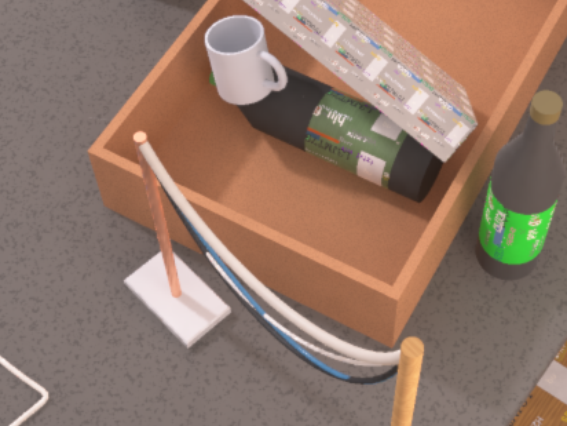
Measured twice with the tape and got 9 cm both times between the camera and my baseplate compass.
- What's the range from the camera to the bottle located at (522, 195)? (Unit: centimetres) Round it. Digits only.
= 120
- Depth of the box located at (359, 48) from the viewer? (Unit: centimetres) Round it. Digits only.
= 124
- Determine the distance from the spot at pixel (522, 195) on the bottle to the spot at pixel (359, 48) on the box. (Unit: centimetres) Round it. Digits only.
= 24
